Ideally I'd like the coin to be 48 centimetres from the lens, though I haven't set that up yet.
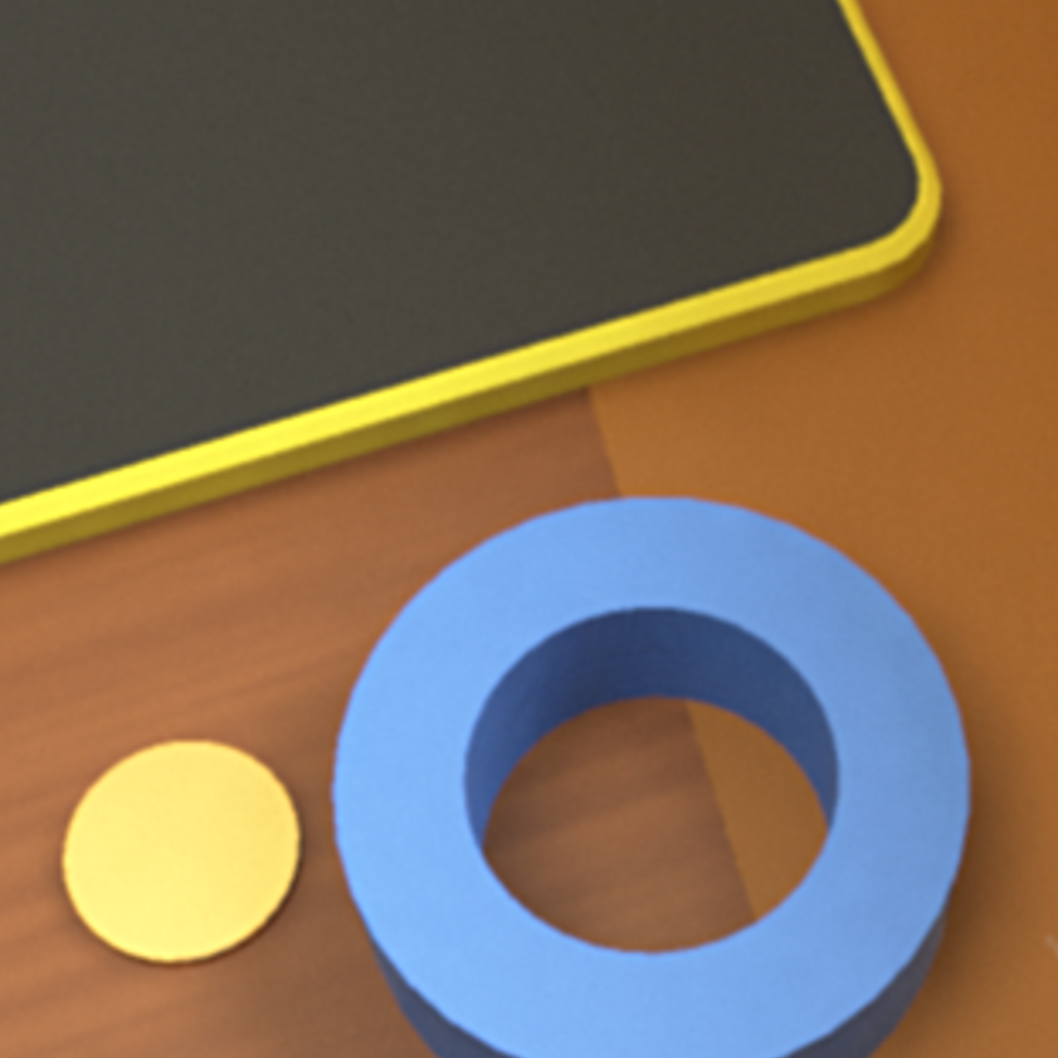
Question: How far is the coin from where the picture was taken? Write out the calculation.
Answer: Physical size ~ 2.1 cm
Edge pixels: (66, 852), (300, 852)
Size in the image = 300 - 66 = 234 px
Focal length ~ 2610 px
Distance = focal length * physical size / size in the image = 2610 * 2.1 / 234 = 23.4 cm
